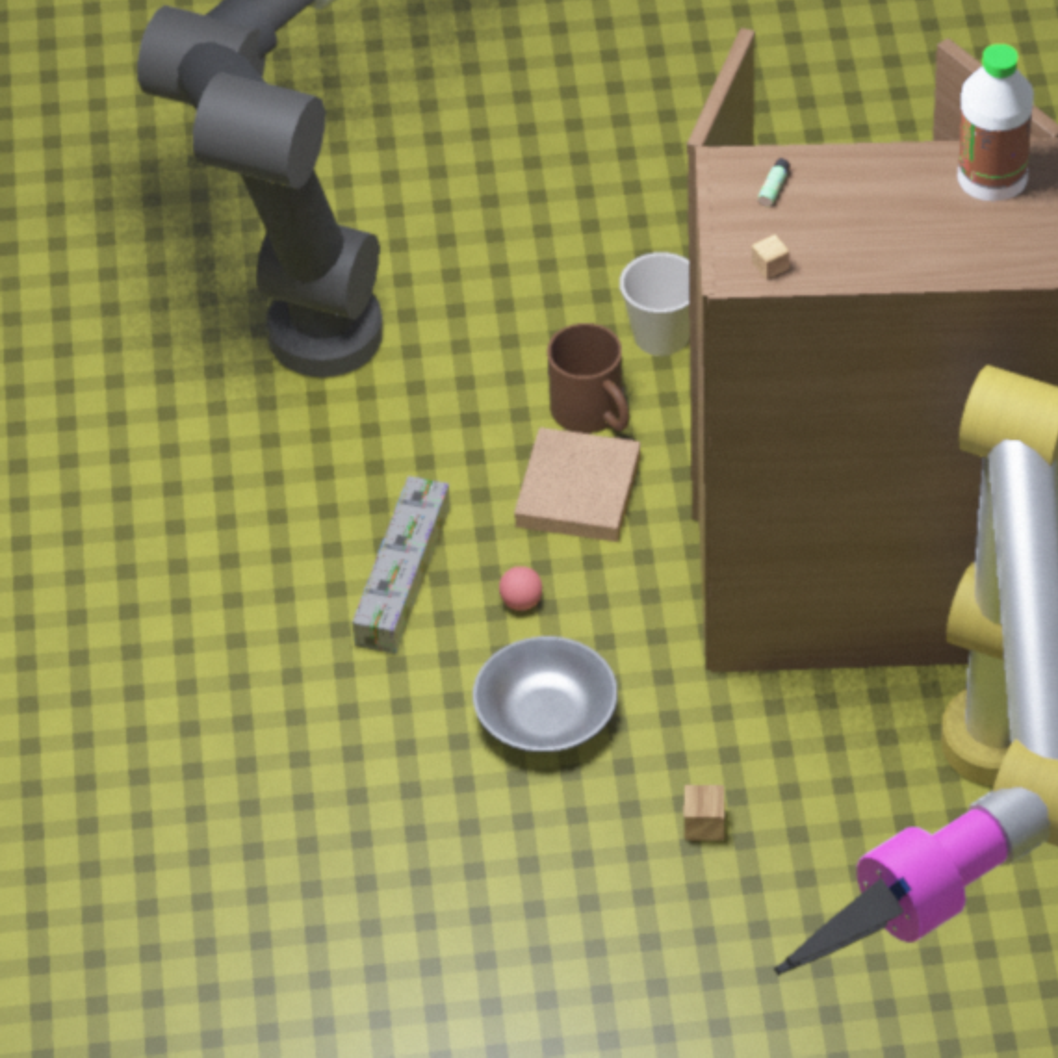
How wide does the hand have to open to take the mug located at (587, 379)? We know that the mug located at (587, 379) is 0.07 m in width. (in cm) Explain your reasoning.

Physical size = 7.0 cm, as given
There's nothing to calculate: the width is 7.0 cm.
